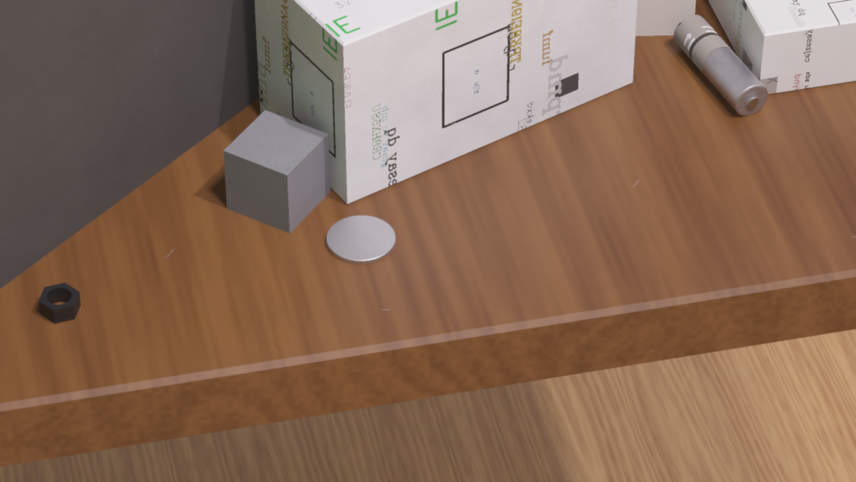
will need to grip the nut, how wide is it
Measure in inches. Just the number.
0.6

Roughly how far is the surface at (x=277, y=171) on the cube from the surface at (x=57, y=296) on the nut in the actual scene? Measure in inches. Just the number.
3.5

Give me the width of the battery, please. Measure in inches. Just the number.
0.6

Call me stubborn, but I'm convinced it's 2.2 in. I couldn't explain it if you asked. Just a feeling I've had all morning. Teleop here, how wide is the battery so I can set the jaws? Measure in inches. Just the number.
0.6

